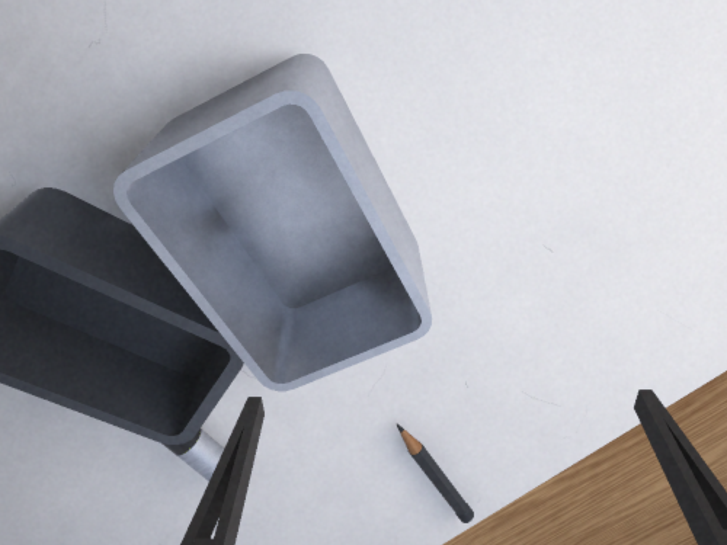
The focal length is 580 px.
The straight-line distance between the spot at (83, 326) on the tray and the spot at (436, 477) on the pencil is 0.208 m.
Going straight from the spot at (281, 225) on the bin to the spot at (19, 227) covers 0.099 m.
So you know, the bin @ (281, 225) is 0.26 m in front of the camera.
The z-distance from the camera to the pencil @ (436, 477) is 0.339 m.
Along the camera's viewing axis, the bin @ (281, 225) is 0.26 m out.
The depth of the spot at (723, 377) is 1.156 m.
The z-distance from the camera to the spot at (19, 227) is 0.224 m.
